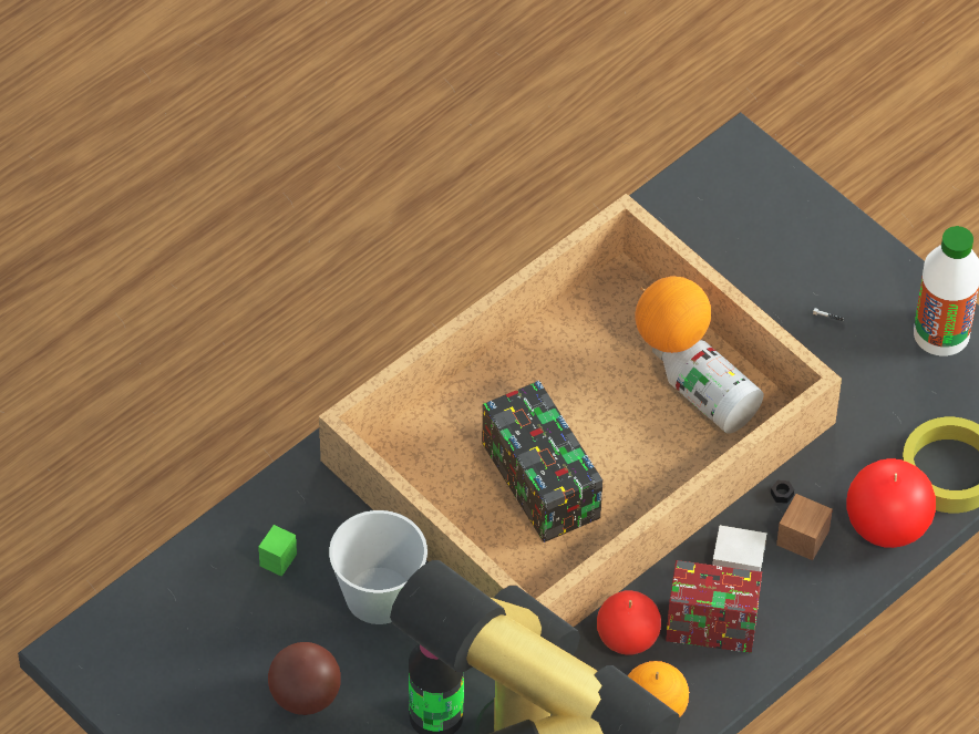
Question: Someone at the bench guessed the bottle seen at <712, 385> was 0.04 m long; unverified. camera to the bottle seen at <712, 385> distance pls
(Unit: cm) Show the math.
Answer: Physical size ≈ 9.4 cm
Edge pixels: (677, 353), (750, 417)
Size in the image = √((750 - 677)² + (417 - 353)²) = 97 px
Focal length ≈ 4030 px
Distance from the camera = focal length × physical size / size in the image = 4030 × 9.4 / 97 = 390.5 cm
